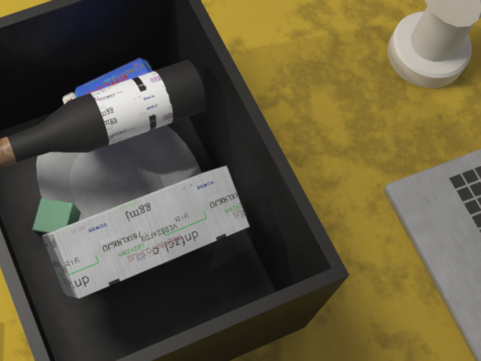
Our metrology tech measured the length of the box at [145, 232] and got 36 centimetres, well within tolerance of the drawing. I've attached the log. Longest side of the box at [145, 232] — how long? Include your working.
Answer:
Physical span ~ 36.0 cm (as stated)
There's nothing to calculate: the length is 36.0 cm.
